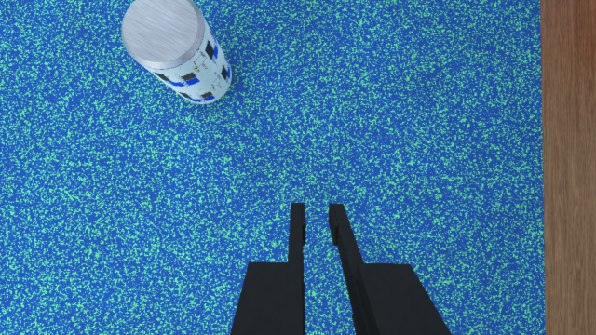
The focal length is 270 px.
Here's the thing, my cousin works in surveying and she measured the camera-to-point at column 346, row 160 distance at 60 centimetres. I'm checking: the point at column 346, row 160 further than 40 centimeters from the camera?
yes

